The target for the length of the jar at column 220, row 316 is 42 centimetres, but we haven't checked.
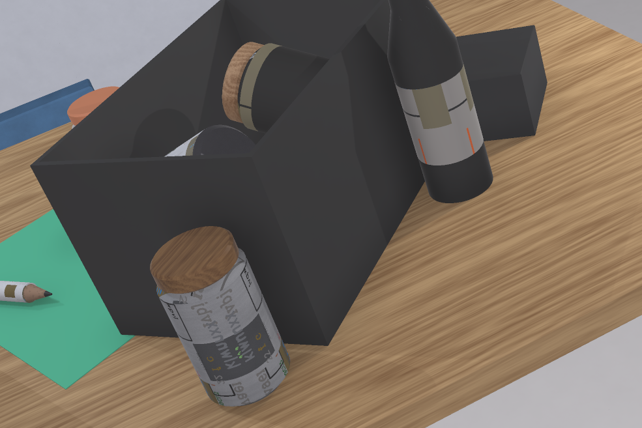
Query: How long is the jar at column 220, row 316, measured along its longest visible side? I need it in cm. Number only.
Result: 13.1
